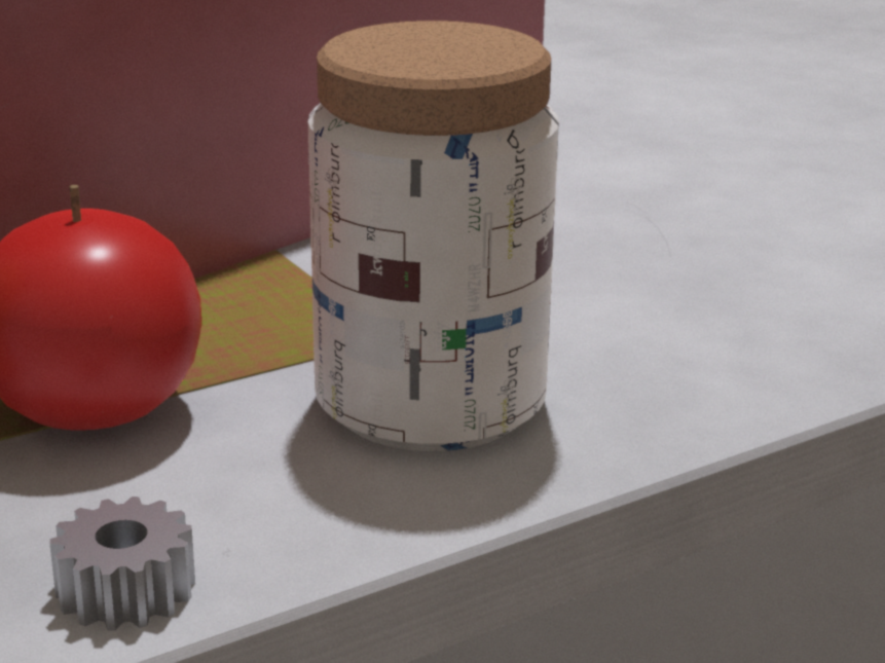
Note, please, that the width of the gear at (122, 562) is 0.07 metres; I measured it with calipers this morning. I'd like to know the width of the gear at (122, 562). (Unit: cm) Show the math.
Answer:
Actual size = 7.0 cm (given)
Answer: 7.0 cm
